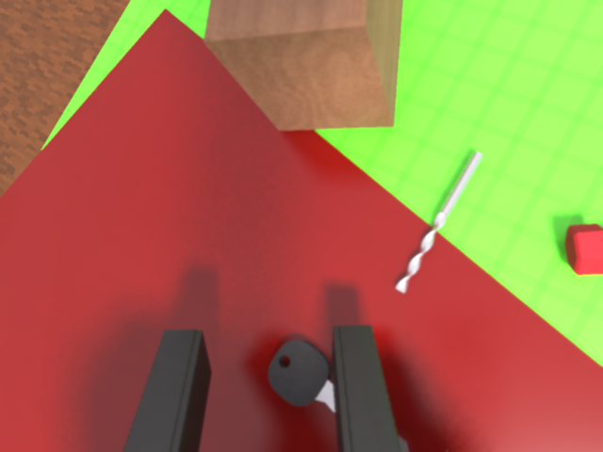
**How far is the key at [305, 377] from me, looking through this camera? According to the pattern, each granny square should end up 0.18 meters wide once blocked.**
0.14 meters

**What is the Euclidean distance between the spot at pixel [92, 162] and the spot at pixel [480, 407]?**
0.17 meters

